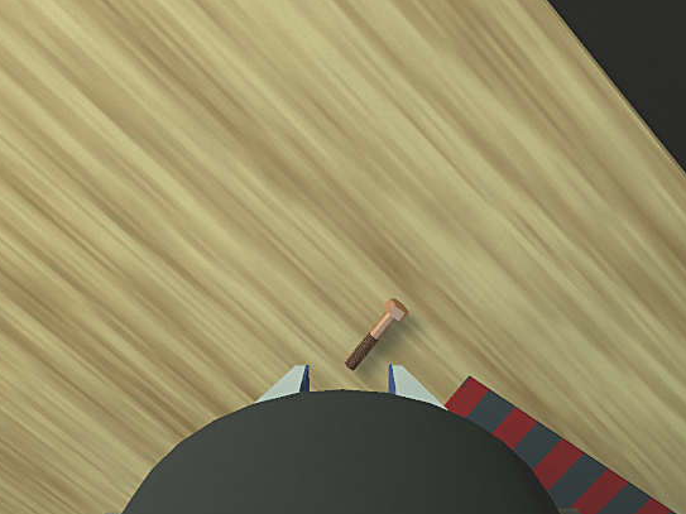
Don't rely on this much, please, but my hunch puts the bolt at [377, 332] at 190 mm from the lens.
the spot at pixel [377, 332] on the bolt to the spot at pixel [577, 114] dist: 119 mm
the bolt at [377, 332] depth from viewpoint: 186 mm
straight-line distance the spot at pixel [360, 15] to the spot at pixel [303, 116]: 43 mm
